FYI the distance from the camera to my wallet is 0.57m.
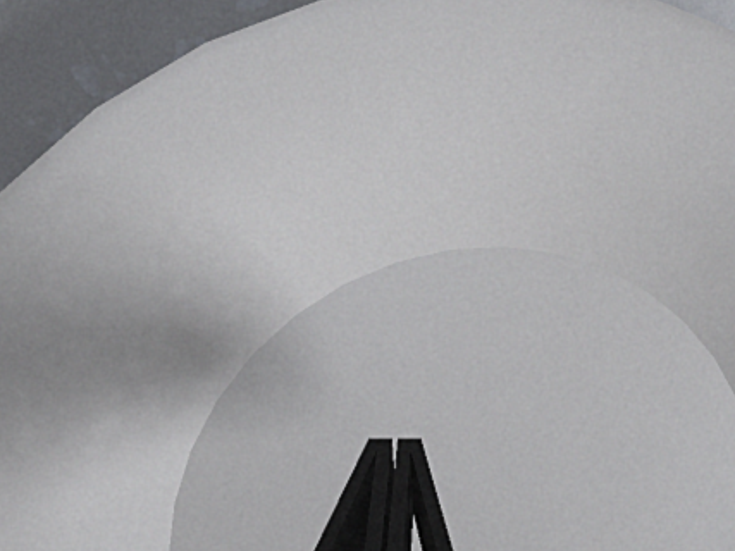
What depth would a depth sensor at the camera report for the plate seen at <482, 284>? 0.142m.
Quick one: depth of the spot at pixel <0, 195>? 0.114m.
